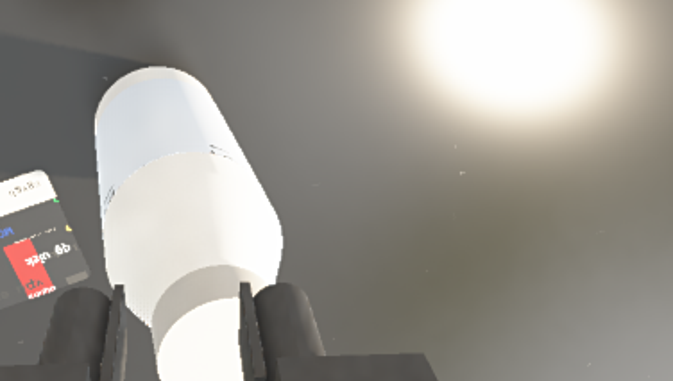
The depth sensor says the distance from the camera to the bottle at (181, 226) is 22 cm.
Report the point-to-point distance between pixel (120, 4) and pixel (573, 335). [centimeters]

approx. 38.9 cm

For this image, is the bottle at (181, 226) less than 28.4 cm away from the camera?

yes

